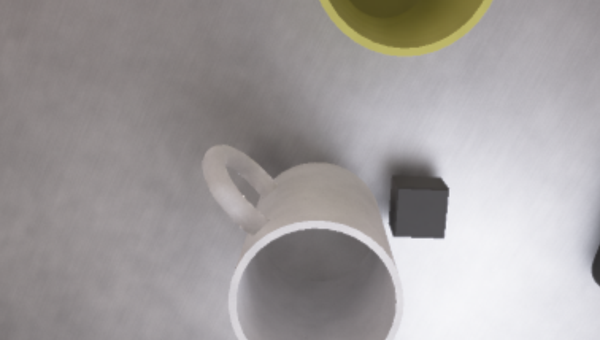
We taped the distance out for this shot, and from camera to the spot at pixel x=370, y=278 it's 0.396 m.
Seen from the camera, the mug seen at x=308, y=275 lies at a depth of 0.439 m.
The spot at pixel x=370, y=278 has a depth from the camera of 0.396 m.
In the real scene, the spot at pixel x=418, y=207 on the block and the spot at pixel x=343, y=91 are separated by 0.083 m, point to point.
